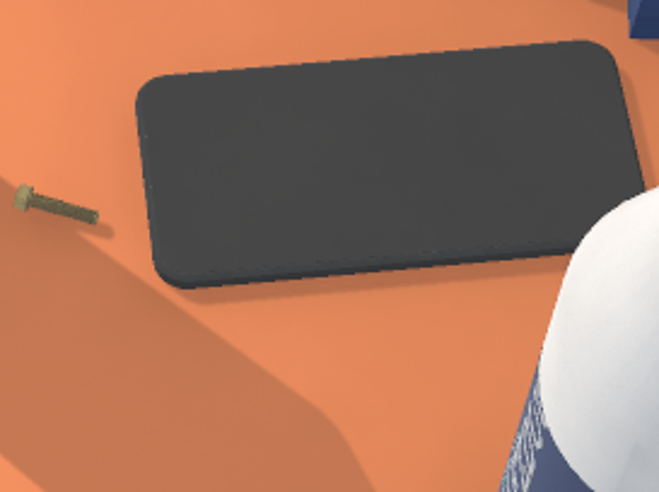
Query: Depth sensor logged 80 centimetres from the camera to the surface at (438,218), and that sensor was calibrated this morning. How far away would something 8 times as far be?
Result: 640 centimetres.
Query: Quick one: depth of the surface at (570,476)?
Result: 60.9 centimetres.
